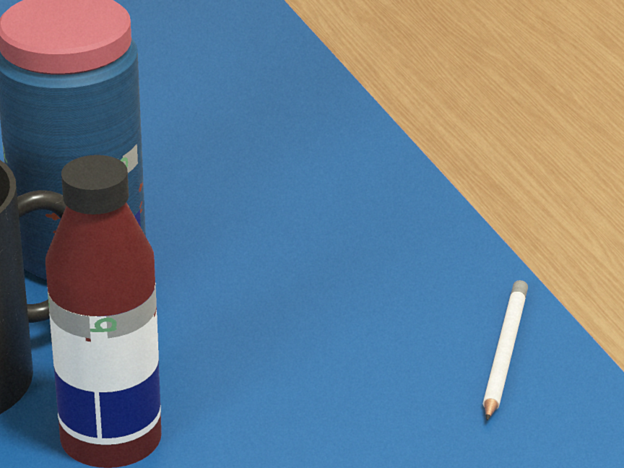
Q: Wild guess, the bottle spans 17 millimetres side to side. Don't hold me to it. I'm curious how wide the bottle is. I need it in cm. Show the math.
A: Distance from the camera ≈ 84.9 cm
Edges: (50, 314), (156, 308)
Apparent span = √((156 − 50)² + (314 − 308)²) = 106 px
Focal length ≈ 1820 px
Physical span = distance from the camera × apparent span / focal length = 84.9 × 106 / 1820 = 4.9 cm
